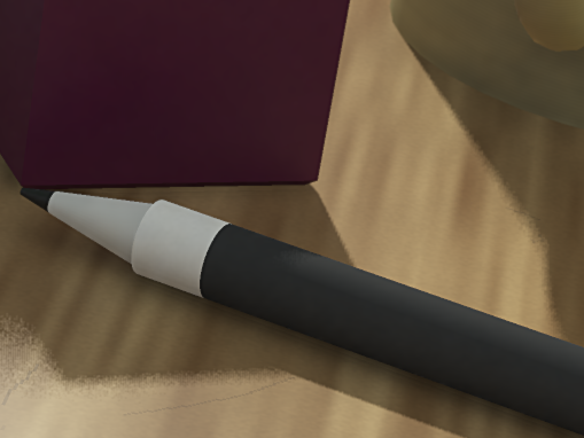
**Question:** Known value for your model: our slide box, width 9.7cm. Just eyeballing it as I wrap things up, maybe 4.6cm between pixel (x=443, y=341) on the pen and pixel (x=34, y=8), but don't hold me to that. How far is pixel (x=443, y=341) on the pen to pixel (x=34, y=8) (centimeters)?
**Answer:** 6.9cm

